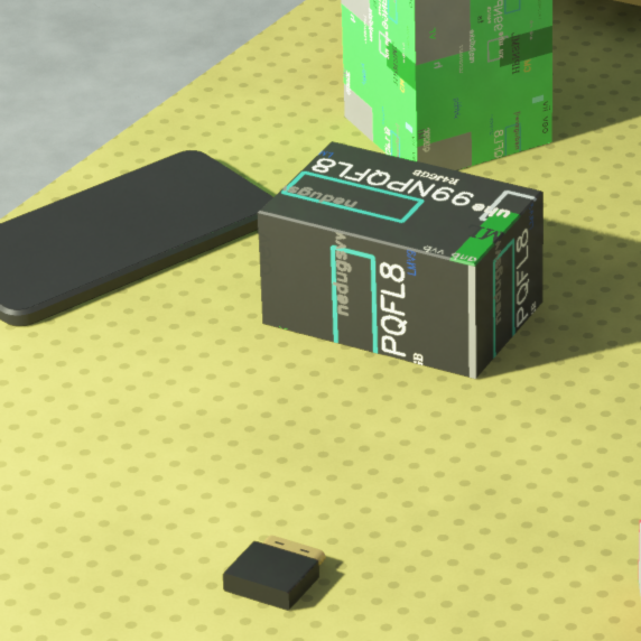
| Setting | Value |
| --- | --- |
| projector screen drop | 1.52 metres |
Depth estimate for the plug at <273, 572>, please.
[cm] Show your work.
Real size ≈ 3.1 cm
Edge pixels: (236, 559), (313, 583)
Apparent size = √((313 − 236)² + (583 − 559)²) = 81 px
Focal length ≈ 3650 px
Depth = focal length × real size ÷ apparent size = 3650 × 3.1 ÷ 81 = 139.7 cm
